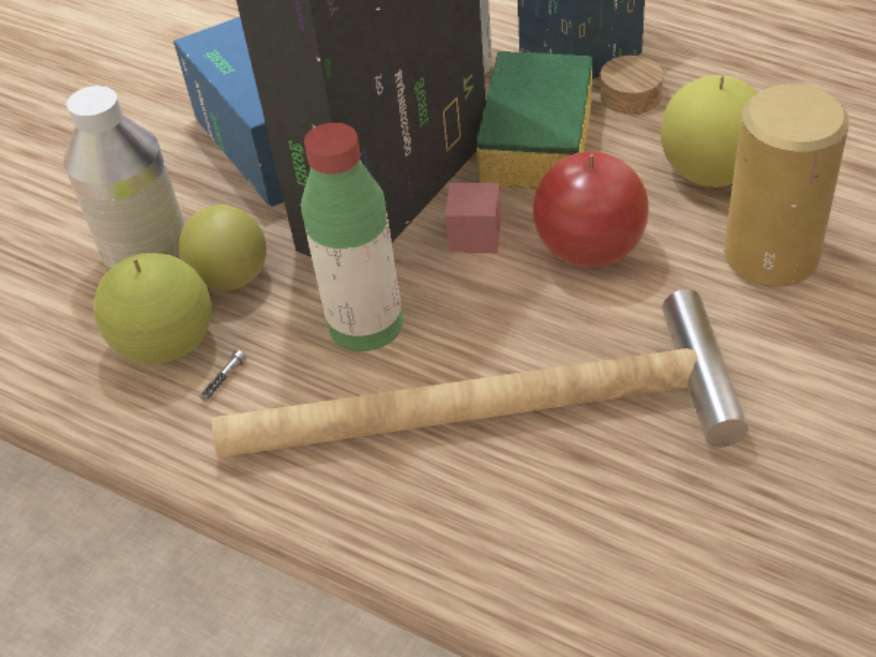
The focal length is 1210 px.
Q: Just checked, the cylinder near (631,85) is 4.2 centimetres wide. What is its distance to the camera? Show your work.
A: Physical size = 4.2 cm (your figure)
Endpoints: (601, 84), (661, 84)
Size in the image = 661 - 601 = 60 px
Depth = focal length * physical size / size in the image = 1210 * 4.2 / 60 = 84.7 cm
